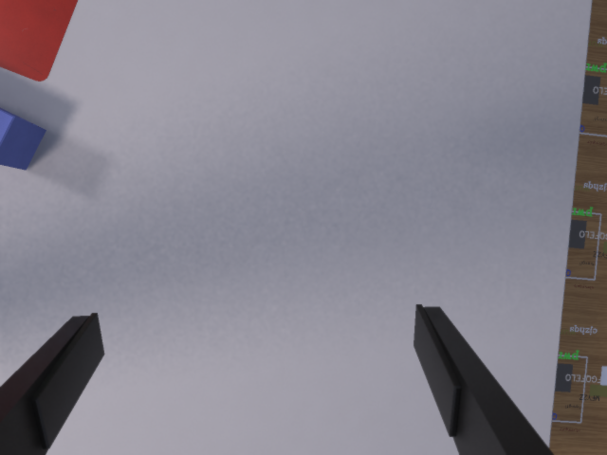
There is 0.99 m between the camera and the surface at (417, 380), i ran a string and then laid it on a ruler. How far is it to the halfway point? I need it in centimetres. 49.5 cm
